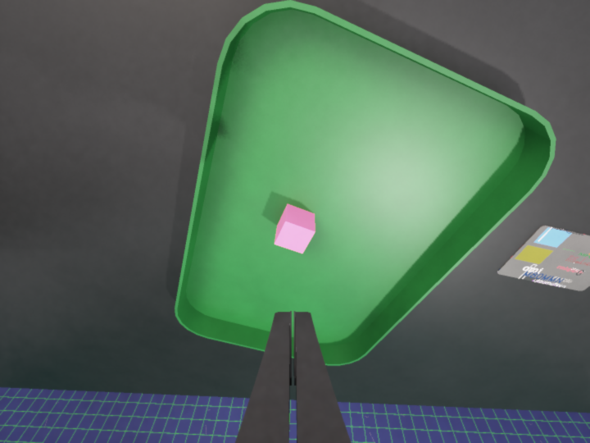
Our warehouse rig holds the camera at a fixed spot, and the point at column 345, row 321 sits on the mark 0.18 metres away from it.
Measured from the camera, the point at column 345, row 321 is 0.18 metres away.
